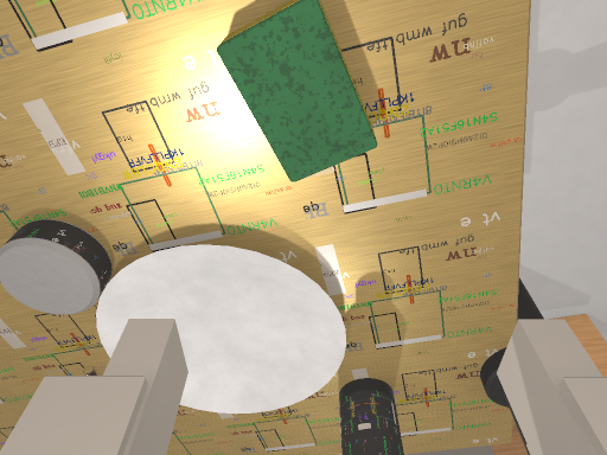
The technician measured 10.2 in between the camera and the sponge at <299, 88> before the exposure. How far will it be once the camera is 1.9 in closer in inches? 8.3 in
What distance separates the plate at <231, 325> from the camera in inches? 16.7 in
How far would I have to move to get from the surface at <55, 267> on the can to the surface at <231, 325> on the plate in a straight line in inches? 6.5 in
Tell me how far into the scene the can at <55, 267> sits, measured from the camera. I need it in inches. 13.6 in
